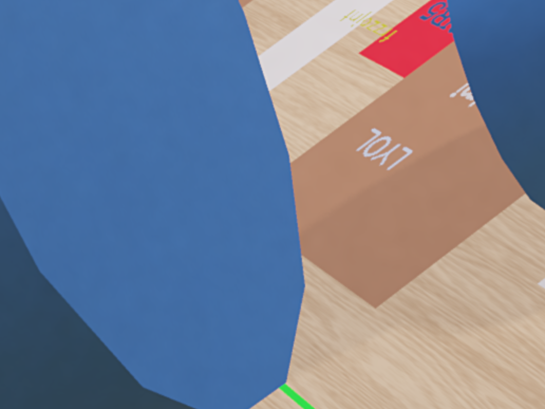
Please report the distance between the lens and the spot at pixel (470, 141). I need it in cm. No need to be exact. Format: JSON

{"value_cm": 126}

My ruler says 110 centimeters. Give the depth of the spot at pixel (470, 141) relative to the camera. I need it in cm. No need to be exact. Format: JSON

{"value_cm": 110}

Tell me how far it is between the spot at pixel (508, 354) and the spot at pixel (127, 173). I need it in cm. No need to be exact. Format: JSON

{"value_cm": 68}

